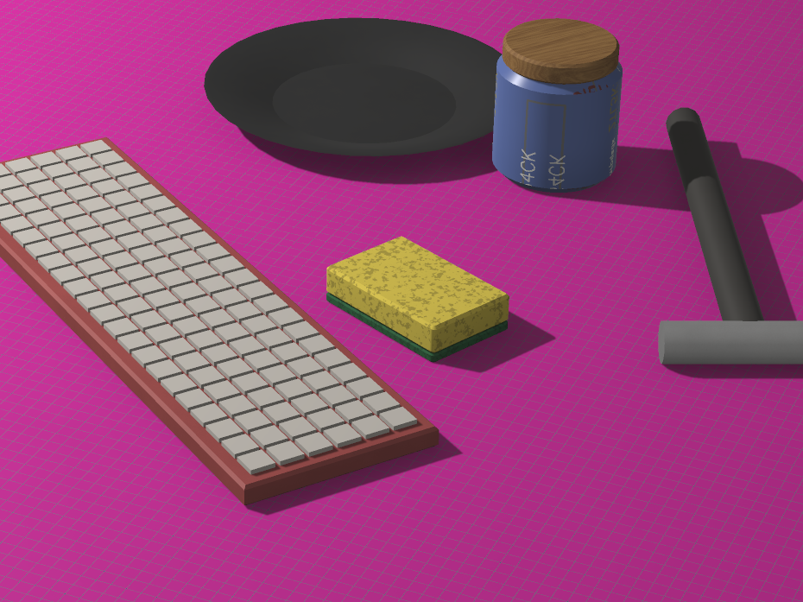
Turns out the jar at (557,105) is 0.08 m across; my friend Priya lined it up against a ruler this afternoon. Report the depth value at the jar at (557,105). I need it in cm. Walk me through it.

Physical size = 8.0 cm, as given
Edge pixels: (495, 101), (619, 109)
Size in the image = sqrt((619 - 495)**2 + (109 - 101)**2) = 124 px
Focal length ~ 2750 px
Depth = focal length * physical size / size in the image = 2750 * 8.0 / 124 = 177.4 cm
